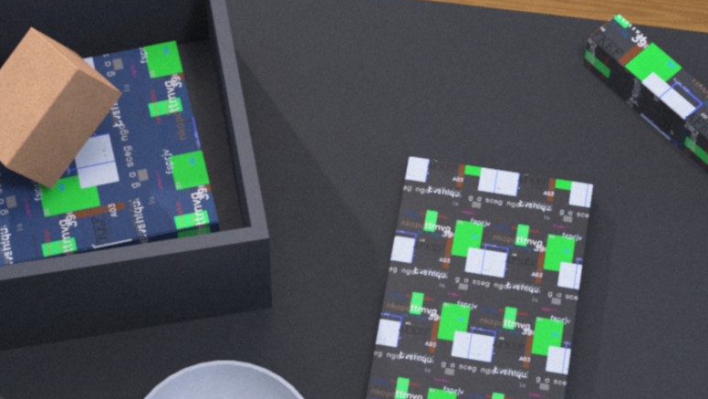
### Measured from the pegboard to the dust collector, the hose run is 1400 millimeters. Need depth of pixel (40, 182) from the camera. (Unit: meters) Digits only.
1.75

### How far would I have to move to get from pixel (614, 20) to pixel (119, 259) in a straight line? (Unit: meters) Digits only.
0.47

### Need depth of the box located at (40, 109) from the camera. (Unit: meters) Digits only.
1.71

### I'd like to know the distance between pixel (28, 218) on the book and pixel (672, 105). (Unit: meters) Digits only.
0.52

